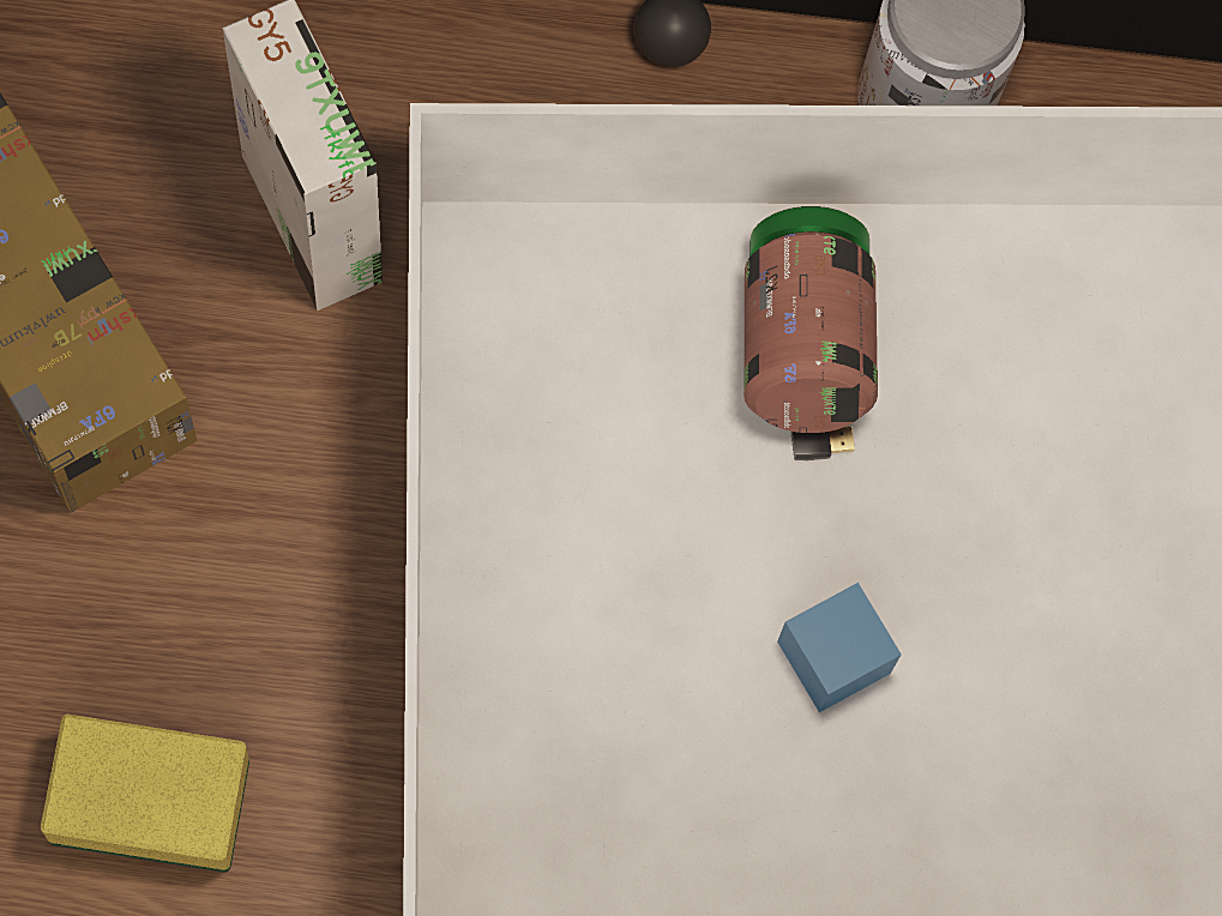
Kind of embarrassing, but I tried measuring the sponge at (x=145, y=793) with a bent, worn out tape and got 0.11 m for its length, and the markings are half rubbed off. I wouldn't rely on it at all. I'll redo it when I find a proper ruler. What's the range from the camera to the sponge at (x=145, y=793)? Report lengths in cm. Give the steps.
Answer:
True size ≈ 9.1 cm
Edges: (50, 778), (240, 807)
Size in the image = √((240 - 50)² + (807 - 778)²) = 192 px
Focal length ≈ 3340 px
Distance from the camera = focal length · true size / size in the image = 3340 · 9.1 / 192 = 158.3 cm
